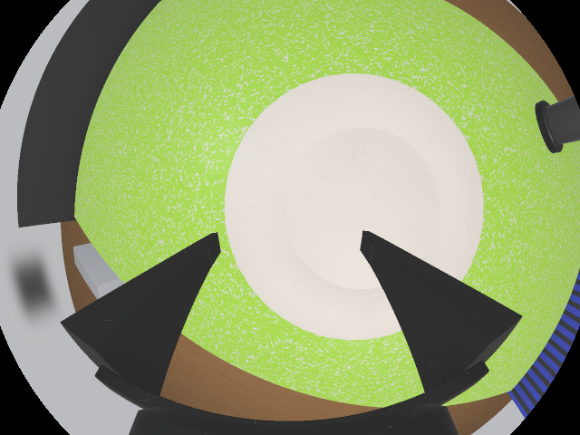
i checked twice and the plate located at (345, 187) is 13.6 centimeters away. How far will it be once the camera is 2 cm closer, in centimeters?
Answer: 11.6 cm
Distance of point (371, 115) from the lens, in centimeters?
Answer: 12.4 cm
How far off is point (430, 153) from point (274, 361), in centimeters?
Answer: 24.5 cm
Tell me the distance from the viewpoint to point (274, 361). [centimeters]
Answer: 16.6 cm
